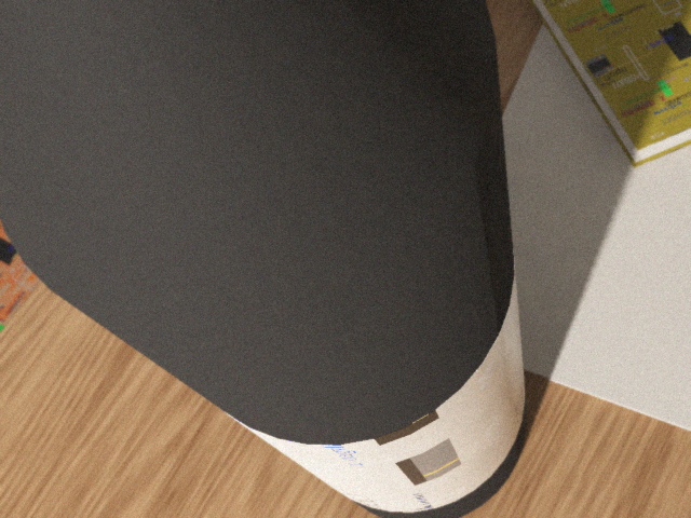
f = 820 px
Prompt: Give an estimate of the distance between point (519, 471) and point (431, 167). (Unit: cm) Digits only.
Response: 24.1

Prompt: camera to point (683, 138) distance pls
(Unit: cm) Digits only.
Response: 36.4

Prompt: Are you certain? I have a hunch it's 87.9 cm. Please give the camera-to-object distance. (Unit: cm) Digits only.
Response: 36.4

